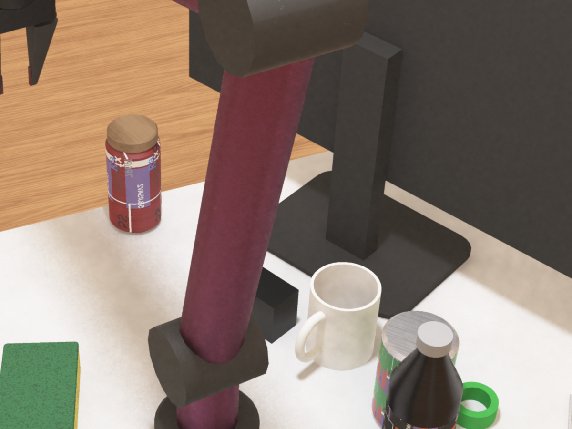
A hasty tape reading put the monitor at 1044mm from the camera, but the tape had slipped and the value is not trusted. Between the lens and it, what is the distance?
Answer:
Roughly 1275mm.
